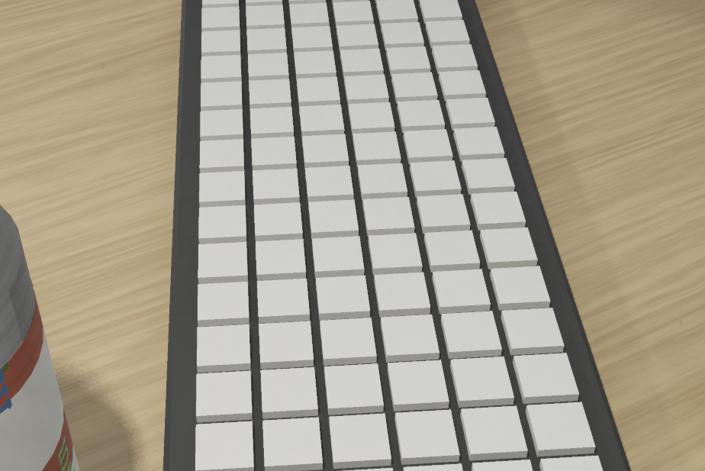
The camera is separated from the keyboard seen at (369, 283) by 37 centimeters.
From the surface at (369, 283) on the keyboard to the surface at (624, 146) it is 14 centimeters.
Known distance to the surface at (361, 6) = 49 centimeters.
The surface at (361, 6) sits 49 centimeters from the camera.
